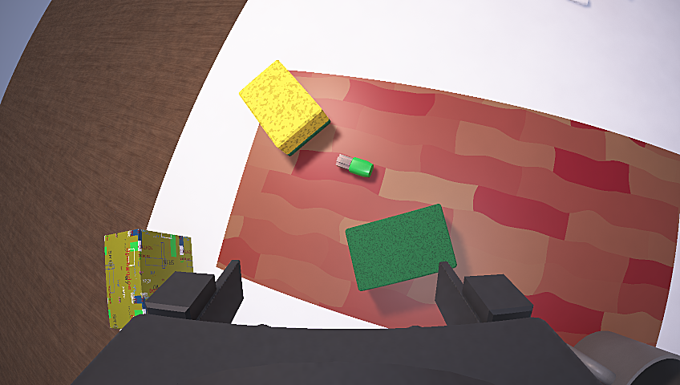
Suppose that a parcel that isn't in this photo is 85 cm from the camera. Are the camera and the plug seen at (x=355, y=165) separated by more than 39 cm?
No

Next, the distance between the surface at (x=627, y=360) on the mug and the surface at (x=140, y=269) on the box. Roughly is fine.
About 42 cm

